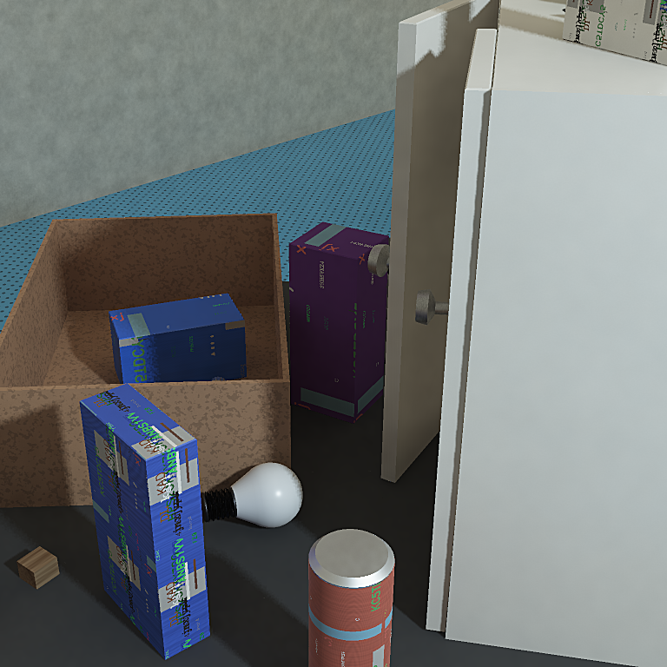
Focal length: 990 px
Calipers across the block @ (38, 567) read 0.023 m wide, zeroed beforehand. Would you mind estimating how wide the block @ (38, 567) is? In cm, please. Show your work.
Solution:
True span ≈ 2.3 cm (from the question)
So the width is 2.3 cm.
